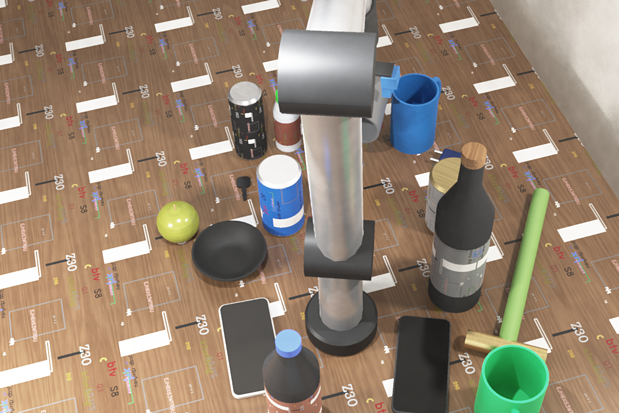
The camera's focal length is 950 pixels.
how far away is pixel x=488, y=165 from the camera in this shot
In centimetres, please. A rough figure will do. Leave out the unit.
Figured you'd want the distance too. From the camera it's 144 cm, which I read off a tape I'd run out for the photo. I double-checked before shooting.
144
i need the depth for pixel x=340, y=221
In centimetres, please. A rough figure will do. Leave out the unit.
101
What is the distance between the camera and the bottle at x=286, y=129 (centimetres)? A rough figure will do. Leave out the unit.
143
